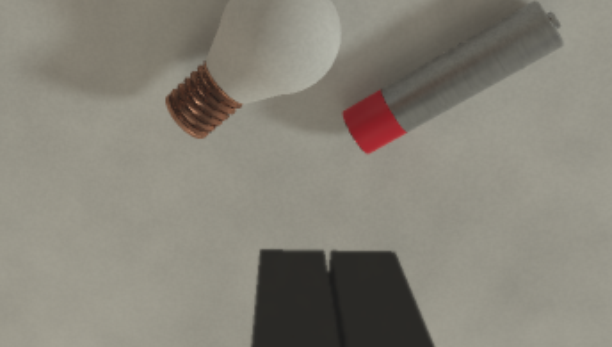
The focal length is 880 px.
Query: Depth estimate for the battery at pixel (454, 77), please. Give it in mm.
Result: around 176 mm
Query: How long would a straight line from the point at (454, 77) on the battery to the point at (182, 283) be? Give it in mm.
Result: around 83 mm
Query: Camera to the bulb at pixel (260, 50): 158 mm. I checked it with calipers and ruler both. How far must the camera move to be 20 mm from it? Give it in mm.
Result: 138 mm
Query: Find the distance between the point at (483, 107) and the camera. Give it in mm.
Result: around 192 mm
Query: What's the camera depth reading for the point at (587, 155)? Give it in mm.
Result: around 199 mm
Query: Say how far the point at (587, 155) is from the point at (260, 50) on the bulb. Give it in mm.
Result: around 82 mm
